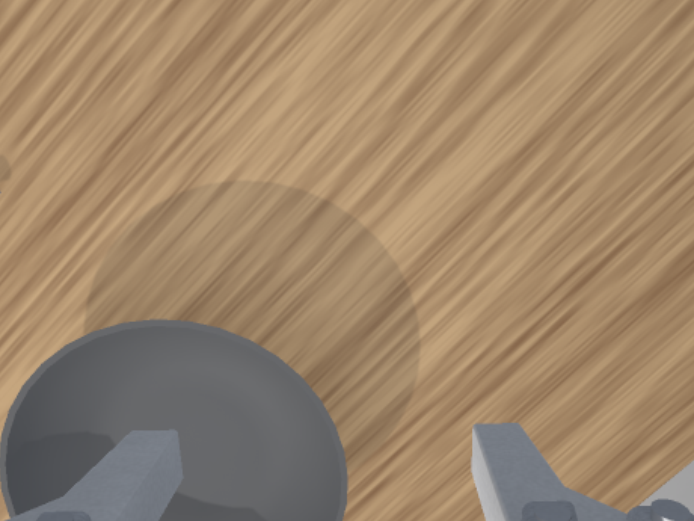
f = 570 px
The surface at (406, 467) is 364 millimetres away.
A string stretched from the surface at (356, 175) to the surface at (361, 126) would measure 27 millimetres.
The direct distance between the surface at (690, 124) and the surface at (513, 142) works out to 101 millimetres.
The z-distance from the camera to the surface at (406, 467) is 364 millimetres.
